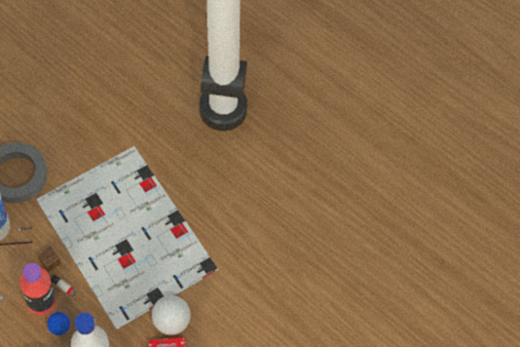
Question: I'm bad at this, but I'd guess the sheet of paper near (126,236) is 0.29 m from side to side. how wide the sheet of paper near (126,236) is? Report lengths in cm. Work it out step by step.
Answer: Depth: about 216.6 cm
Opposite edges: (77, 265), (174, 205)
Apparent size = sqrt((174 - 77)^2 + (265 - 205)^2) = 114 px
Focal length: about 1190 px
Physical size = depth * apparent size / focal length = 216.6 * 114 / 1190 = 20.7 cm
